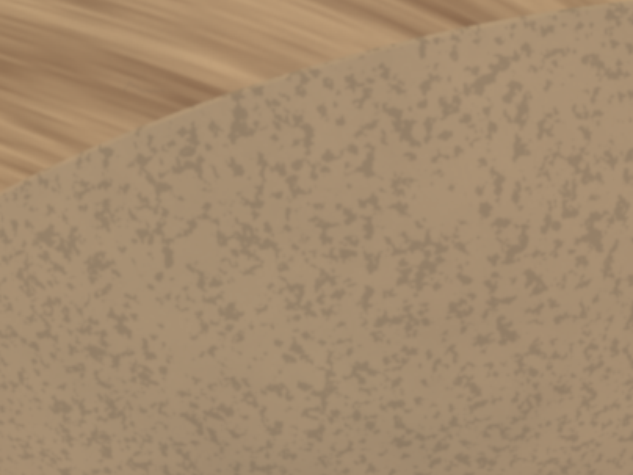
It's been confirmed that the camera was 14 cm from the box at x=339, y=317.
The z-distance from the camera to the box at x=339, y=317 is 14 cm.
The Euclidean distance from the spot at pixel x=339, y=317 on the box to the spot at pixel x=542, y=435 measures 8.5 cm.
